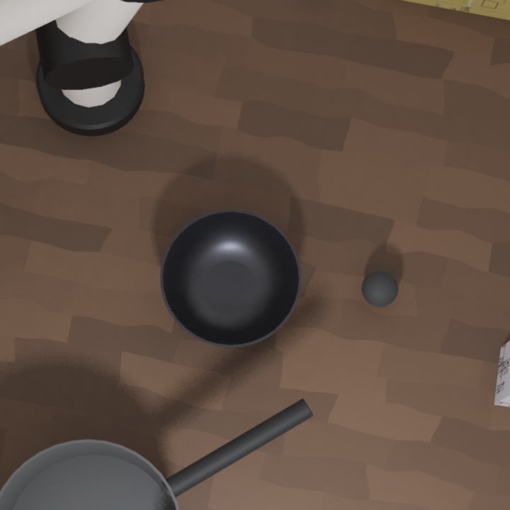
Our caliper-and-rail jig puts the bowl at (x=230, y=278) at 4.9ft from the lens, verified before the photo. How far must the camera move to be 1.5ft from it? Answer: 3.4ft
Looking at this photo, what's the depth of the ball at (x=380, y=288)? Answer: ~4.8ft
